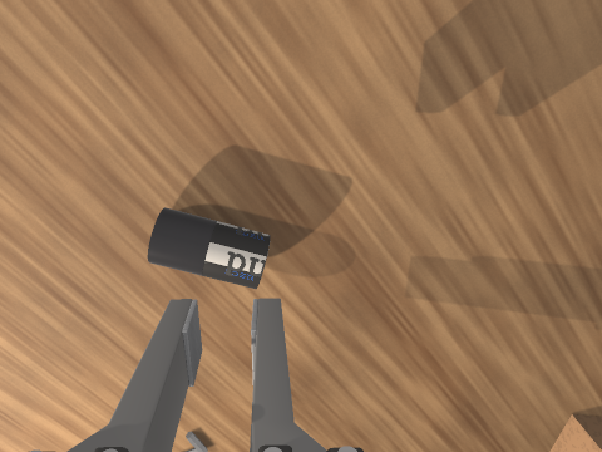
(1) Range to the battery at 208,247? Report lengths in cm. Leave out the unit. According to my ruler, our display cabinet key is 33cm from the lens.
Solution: 15.8
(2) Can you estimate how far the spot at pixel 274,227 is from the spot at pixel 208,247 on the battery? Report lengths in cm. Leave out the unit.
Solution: 3.7
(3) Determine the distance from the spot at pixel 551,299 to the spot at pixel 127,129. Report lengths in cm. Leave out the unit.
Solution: 22.6
